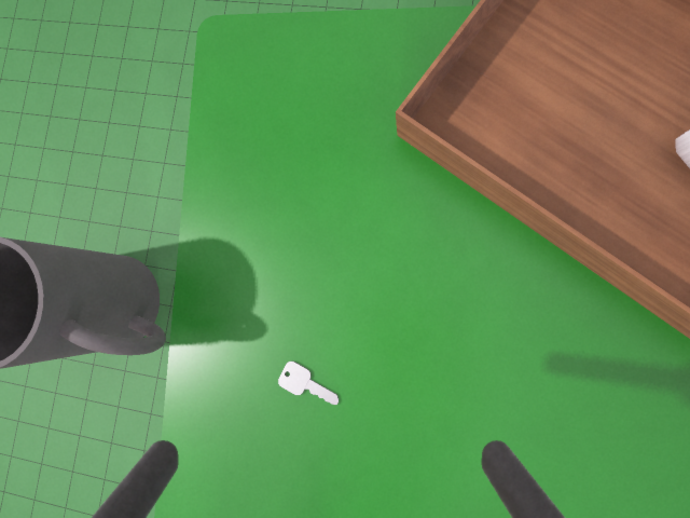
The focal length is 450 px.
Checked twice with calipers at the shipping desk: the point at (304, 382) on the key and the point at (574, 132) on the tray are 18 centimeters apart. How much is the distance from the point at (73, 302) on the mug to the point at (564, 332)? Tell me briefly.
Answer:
I get 21.6 centimeters.
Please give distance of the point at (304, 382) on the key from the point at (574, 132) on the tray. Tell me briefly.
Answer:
Based on your figure, 18 centimeters.
